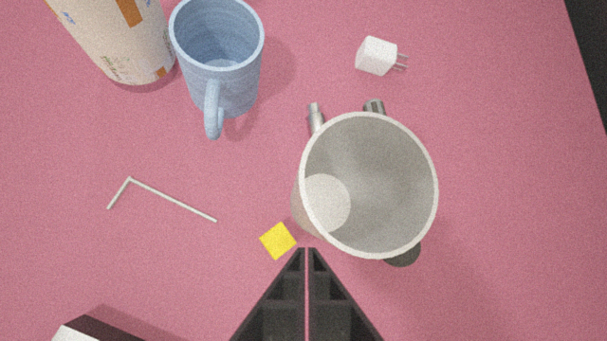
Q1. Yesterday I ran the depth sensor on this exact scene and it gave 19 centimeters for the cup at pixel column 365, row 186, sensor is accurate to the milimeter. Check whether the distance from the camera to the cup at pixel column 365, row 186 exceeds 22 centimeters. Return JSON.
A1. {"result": false}

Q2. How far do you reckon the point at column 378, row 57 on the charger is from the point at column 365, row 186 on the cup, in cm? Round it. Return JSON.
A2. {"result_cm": 11}

